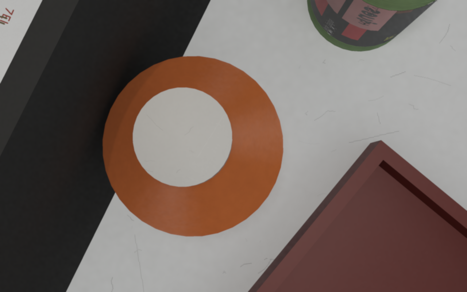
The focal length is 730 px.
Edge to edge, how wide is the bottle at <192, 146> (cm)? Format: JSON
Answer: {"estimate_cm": 6.7}
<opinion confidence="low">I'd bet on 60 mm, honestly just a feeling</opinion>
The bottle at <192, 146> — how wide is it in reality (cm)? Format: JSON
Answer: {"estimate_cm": 6.7}
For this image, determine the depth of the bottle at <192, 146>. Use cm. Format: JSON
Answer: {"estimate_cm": 21.9}
